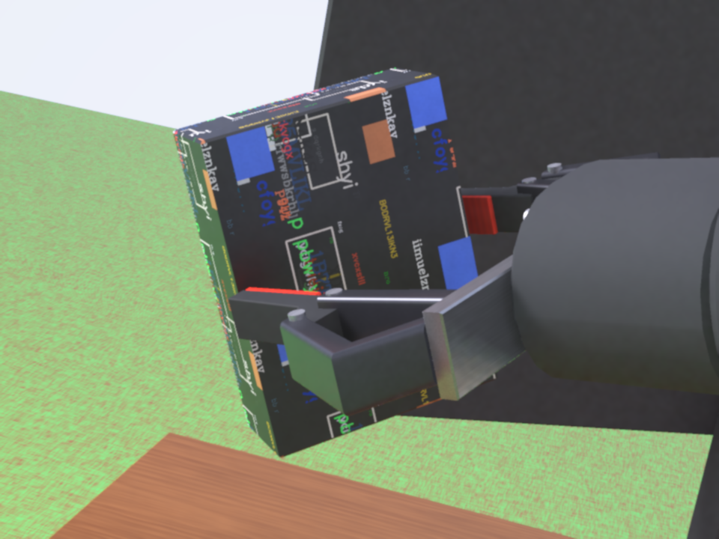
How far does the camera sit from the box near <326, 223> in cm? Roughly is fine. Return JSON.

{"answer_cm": 41}

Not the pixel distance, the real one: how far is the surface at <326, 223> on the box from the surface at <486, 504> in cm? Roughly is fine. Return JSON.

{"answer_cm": 211}

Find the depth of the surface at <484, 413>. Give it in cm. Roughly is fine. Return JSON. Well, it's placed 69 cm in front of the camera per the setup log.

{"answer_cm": 69}

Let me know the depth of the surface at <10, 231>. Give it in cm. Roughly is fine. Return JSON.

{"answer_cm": 366}

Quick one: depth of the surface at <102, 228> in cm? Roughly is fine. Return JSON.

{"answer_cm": 385}

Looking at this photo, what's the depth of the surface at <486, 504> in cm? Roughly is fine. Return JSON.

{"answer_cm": 247}

